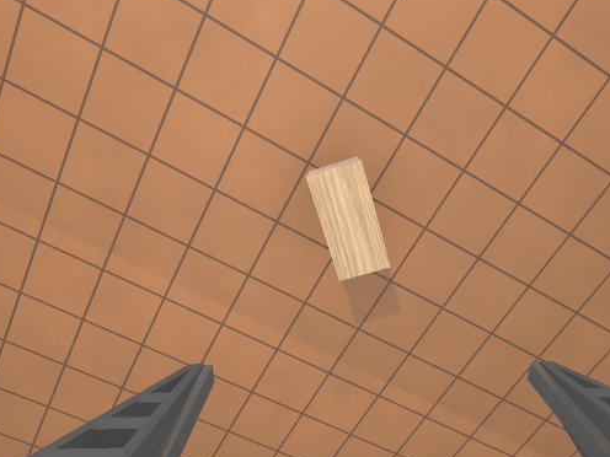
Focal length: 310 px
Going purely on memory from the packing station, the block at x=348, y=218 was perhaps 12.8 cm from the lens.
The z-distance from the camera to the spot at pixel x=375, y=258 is 18.3 cm.
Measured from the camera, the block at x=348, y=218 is 17.7 cm away.
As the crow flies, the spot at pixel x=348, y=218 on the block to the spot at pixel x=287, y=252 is 6.1 cm.
